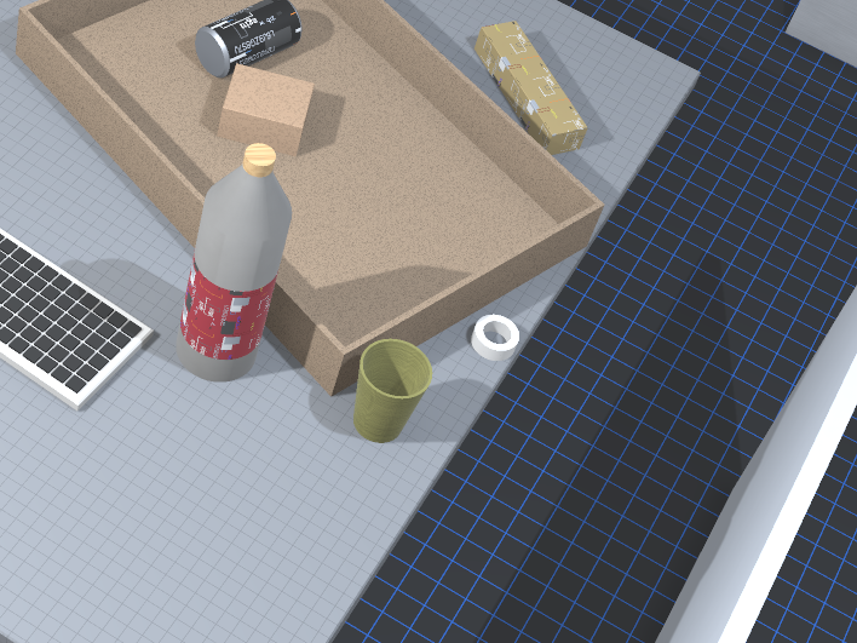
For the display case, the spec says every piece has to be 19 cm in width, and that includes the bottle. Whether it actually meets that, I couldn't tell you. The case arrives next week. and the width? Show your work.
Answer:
Distance ≈ 193.4 cm
Opposite edges: (193, 253), (278, 270)
Apparent size = √((278 - 193)² + (270 - 253)²) = 87 px
Focal length ≈ 1930 px
True size = distance × apparent size / focal length = 193.4 × 87 / 1930 = 8.7 cm
